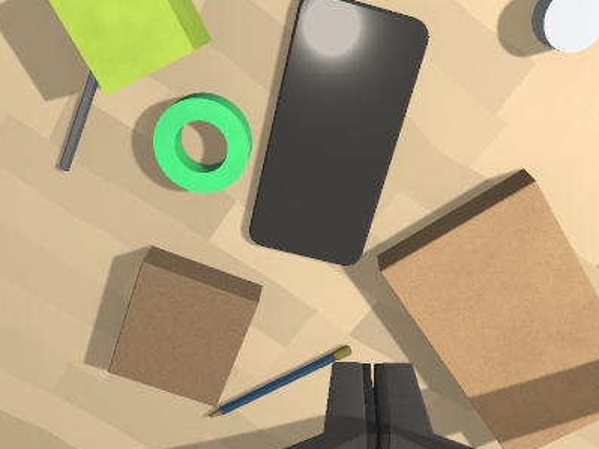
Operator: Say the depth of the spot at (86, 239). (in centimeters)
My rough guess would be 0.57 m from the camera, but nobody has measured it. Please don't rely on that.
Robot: 43.6
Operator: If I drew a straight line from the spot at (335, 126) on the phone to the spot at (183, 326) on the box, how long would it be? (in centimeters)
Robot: 16.6
